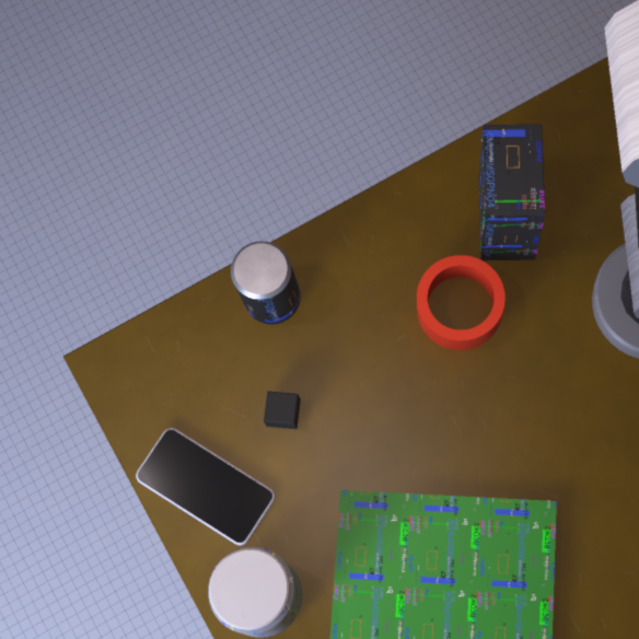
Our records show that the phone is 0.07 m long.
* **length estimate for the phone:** 0.07 m.
